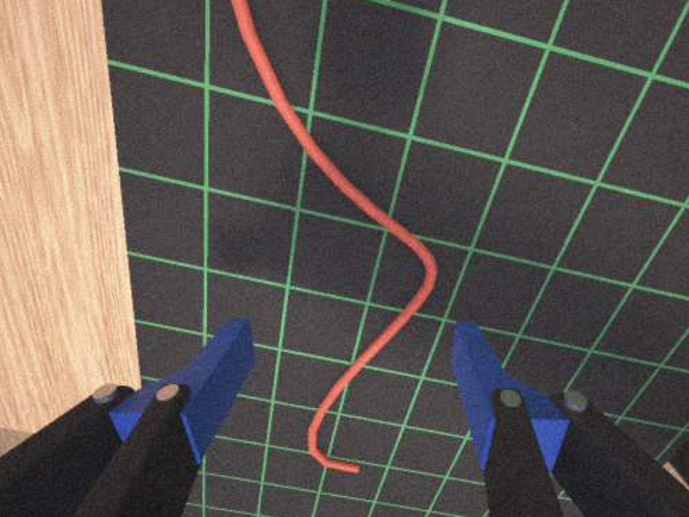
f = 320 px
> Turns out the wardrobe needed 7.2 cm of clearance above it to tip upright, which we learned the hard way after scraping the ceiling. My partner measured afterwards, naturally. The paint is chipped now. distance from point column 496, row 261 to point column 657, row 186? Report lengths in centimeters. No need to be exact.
8
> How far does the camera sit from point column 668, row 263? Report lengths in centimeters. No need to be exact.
14
